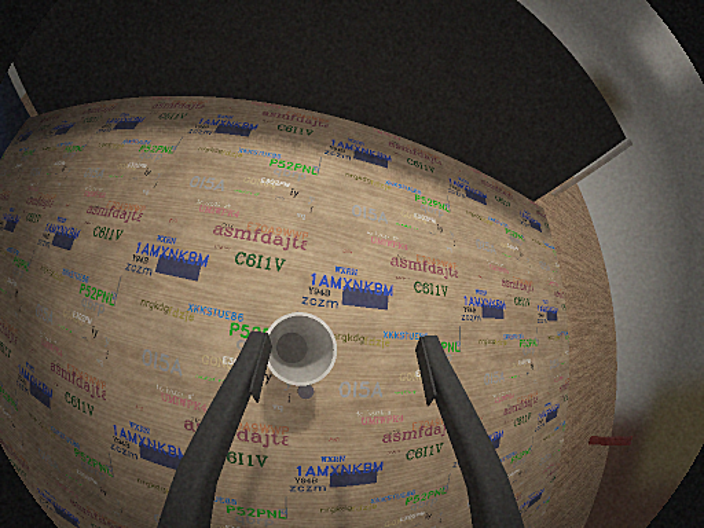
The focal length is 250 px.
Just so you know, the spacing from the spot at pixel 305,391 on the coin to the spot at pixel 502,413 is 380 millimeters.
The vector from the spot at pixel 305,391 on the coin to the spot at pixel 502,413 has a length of 380 millimeters.
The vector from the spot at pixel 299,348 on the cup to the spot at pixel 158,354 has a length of 189 millimeters.
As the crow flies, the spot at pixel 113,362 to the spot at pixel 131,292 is 103 millimeters.
